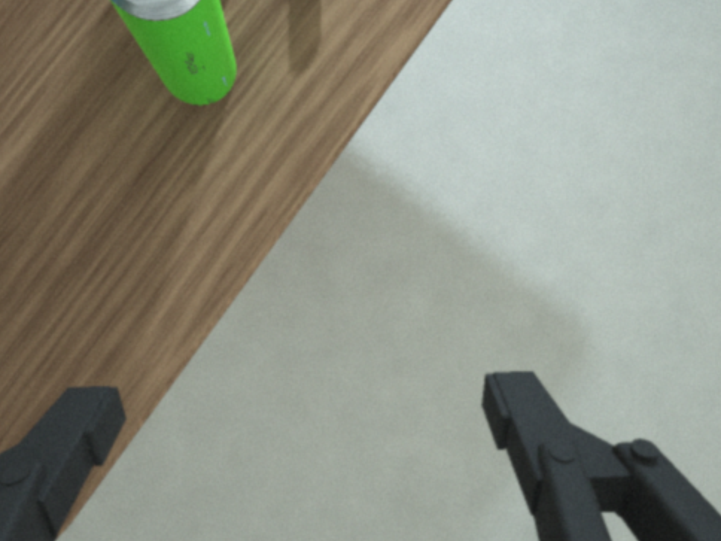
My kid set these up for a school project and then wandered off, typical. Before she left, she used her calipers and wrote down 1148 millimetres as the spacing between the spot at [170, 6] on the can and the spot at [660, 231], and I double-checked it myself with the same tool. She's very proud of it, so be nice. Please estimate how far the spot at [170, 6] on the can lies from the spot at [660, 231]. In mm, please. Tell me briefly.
Straight line: 1148 millimetres.
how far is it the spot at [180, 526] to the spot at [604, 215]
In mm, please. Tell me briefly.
Straight line: 1052 millimetres.
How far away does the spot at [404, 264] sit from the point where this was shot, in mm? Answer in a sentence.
That's 1072 millimetres.
